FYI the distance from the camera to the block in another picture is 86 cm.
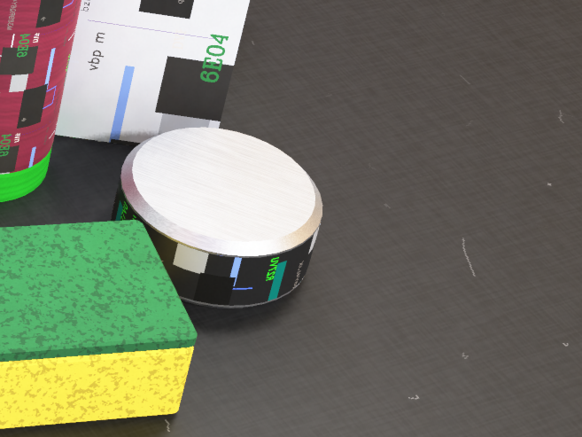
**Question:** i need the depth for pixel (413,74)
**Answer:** 129.4 cm

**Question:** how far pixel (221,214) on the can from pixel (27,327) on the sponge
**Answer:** 12.3 cm

